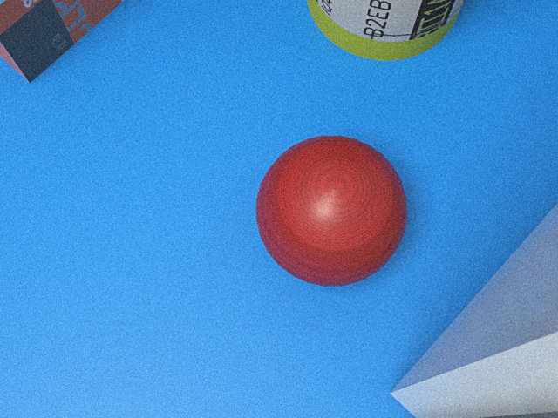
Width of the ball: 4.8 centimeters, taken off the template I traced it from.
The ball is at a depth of 22.3 centimeters.
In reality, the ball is 4.8 centimeters wide.
